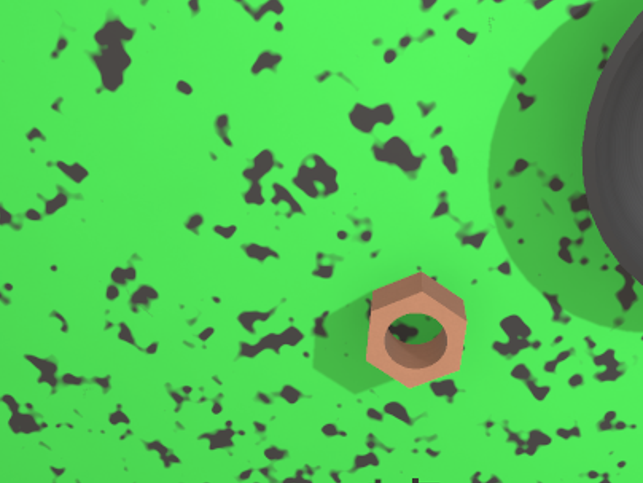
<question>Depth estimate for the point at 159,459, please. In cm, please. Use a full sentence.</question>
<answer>The distance from the camera to the point at 159,459 is 23.8 centimetres.</answer>
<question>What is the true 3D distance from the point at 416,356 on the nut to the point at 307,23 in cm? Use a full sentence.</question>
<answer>Between the point at 416,356 on the nut and the point at 307,23, the distance is 9.4 centimetres.</answer>
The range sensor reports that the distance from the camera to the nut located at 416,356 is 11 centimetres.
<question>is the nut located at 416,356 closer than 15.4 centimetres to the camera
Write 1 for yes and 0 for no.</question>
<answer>1</answer>
